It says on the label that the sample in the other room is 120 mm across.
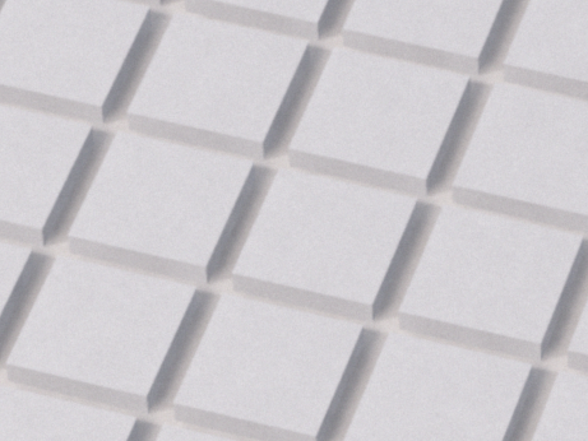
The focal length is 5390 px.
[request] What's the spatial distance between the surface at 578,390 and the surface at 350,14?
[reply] 61 mm
